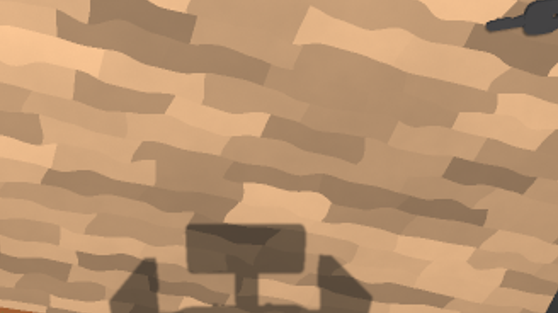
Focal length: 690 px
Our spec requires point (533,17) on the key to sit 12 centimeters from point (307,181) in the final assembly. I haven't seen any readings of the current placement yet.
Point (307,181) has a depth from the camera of 51 centimeters.
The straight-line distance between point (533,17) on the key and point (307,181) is 19 centimeters.
